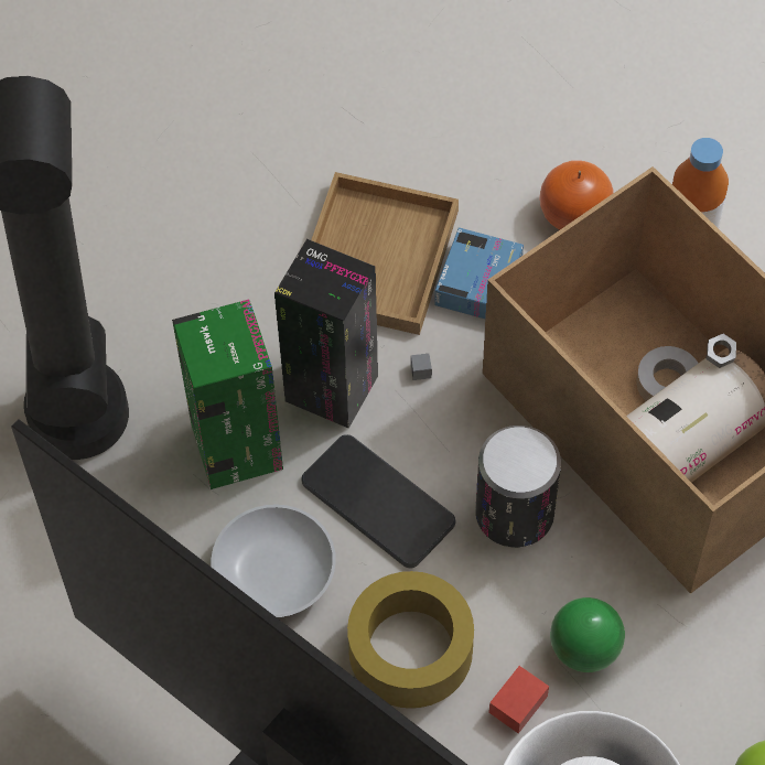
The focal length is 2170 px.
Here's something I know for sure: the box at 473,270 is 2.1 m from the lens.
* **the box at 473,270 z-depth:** 2.1 m
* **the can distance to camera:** 1.9 m
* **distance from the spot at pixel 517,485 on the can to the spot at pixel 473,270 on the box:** 0.3 m
